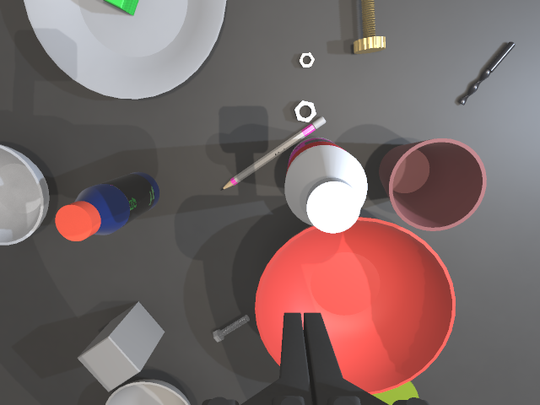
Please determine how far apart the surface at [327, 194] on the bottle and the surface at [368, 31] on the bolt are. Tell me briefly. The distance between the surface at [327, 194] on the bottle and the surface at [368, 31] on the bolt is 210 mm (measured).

The stated value is 210 mm.

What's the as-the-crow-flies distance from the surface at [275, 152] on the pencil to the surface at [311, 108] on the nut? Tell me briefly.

I get 57 mm.

